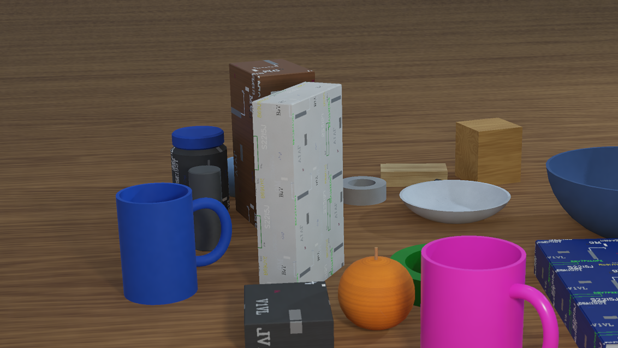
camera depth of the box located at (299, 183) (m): 0.836
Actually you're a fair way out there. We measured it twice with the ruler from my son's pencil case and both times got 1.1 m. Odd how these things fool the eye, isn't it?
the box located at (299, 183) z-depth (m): 1.1
